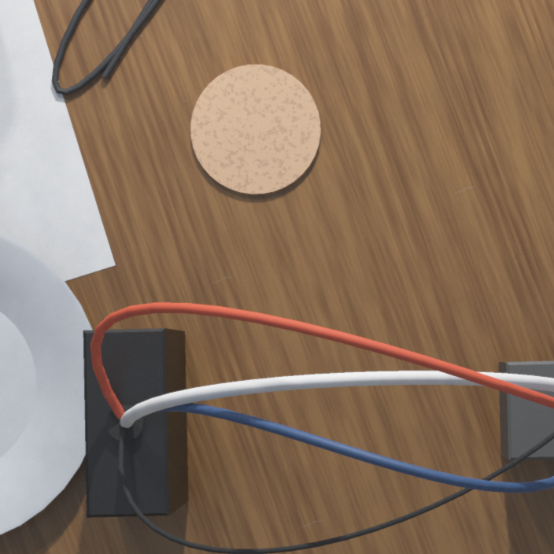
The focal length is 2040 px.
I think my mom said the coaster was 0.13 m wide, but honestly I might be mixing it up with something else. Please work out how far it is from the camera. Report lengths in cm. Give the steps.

True size ≈ 9.2 cm
Endpoints: (190, 129), (319, 129)
Apparent size = 319 − 190 = 129 px
Depth = focal length × true size ÷ apparent size = 2040 × 9.2 ÷ 129 = 145.5 cm
